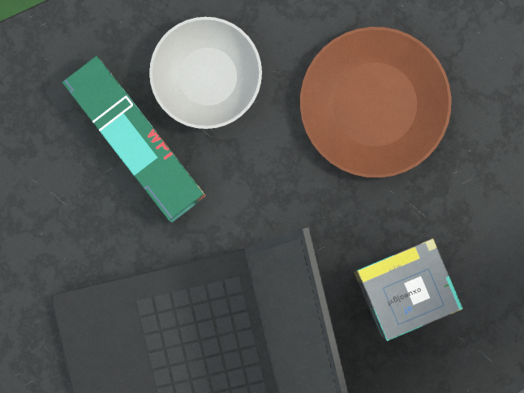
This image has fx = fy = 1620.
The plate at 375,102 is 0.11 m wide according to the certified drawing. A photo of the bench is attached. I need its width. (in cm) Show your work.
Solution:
Real size ≈ 11.0 cm (given)
So the width is 11.0 cm.
